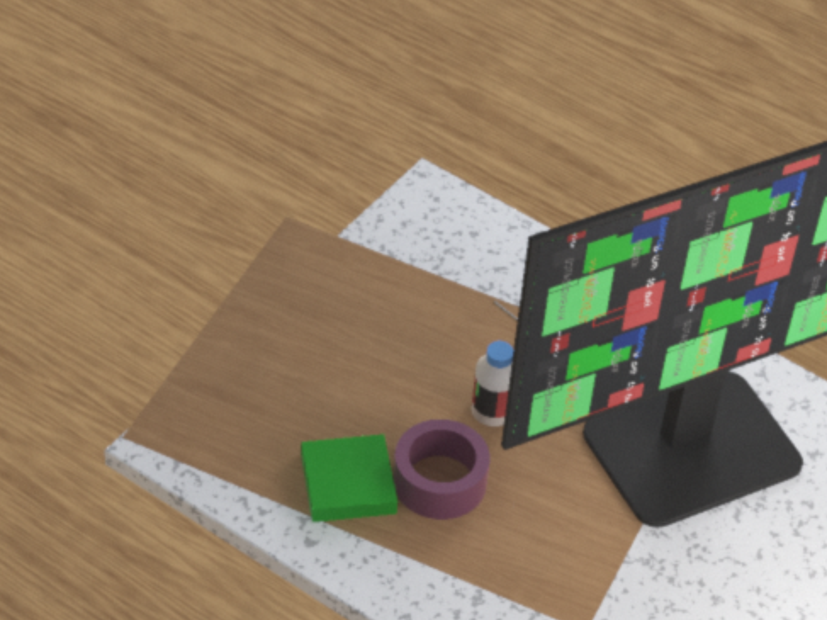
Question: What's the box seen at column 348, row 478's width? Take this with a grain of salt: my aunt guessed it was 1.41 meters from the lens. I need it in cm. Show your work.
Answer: Distance: about 248.3 cm
Edges: (307, 482), (391, 473)
Size in pixels = sqrt((391 - 307)^2 + (482 - 473)^2) = 84 px
Focal length: about 2220 px
True size = distance * size in pixels / focal length = 248.3 * 84 / 2220 = 9.4 cm
